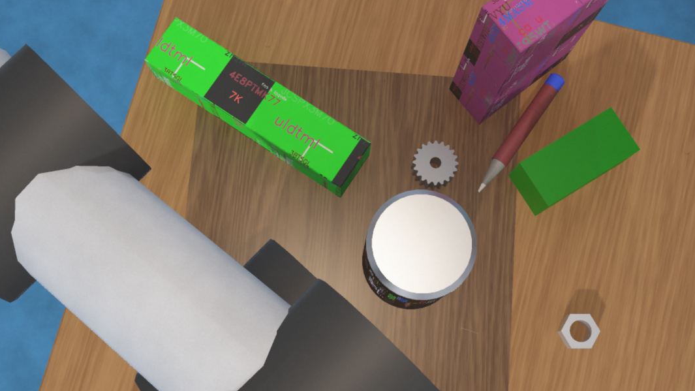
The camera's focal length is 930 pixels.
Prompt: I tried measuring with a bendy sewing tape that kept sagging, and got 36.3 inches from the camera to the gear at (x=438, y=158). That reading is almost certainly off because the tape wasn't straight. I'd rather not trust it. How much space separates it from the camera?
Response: The depth is 28.2 inches.

